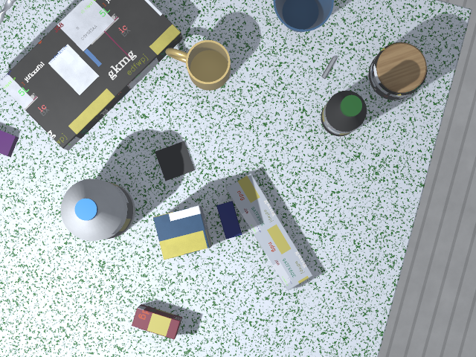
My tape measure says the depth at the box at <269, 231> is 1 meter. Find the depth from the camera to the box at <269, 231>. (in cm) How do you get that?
Distance = 100.0 cm, as given
So the depth is 100.0 cm.
